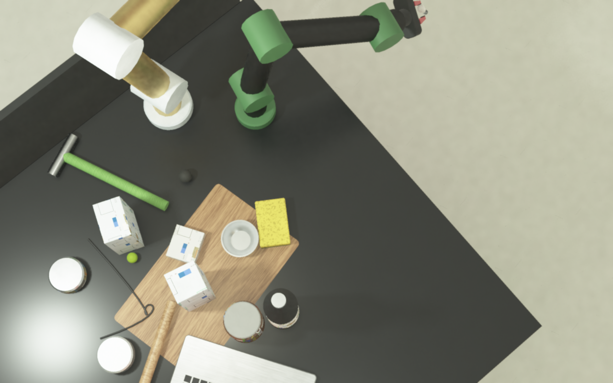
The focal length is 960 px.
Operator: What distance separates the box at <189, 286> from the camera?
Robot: 209 cm
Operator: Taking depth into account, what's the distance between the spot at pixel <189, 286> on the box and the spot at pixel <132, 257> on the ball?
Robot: 25 cm
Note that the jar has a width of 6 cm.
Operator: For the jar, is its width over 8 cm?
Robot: no
